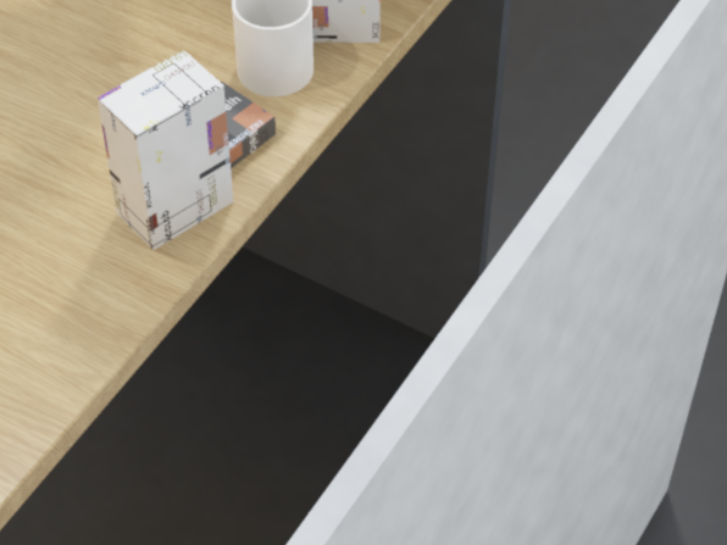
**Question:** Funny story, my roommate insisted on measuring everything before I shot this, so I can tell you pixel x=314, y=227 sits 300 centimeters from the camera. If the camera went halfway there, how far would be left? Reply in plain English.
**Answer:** That would be 150 centimeters.

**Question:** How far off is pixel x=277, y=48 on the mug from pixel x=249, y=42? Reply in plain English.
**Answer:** 3 centimeters

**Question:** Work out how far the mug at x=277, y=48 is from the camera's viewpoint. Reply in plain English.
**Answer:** 199 centimeters from the camera.

